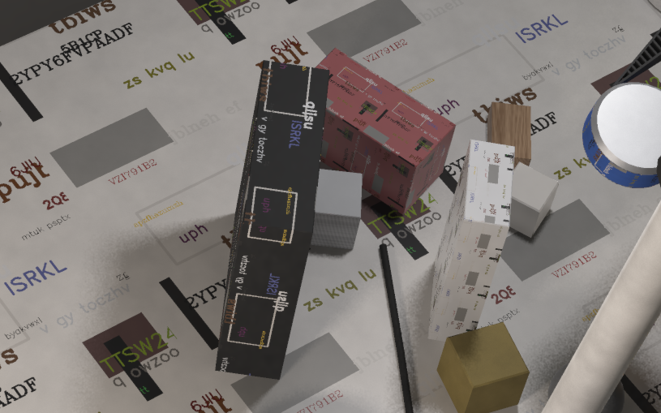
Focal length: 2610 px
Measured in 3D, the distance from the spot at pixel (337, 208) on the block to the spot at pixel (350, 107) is 0.3 ft.
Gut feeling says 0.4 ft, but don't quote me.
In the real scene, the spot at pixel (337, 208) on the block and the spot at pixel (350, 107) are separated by 0.3 ft, point to point.
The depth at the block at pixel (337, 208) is 7.7 ft.
